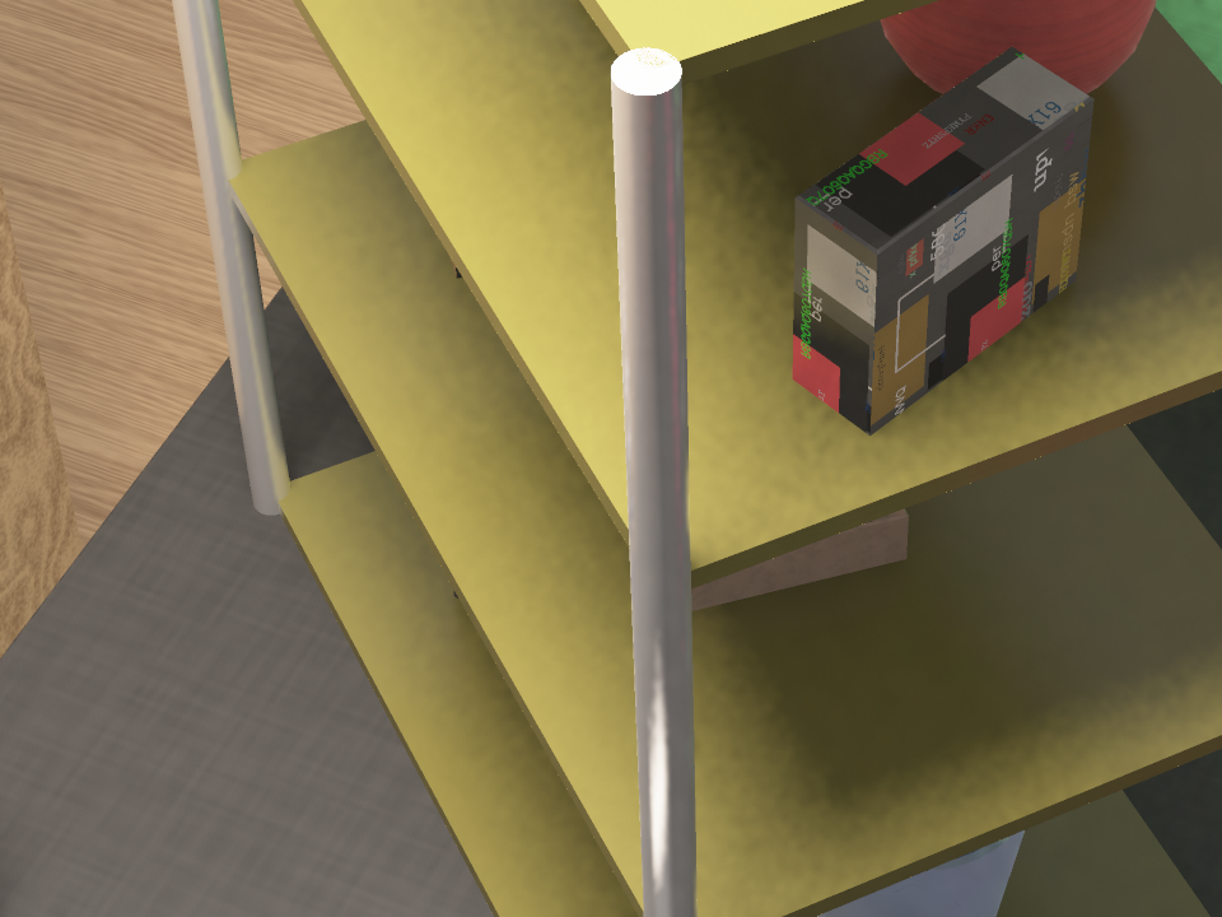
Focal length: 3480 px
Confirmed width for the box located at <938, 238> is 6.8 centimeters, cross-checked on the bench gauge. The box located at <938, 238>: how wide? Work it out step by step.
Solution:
Actual size = 6.8 cm, as given
Answer: 6.8 cm
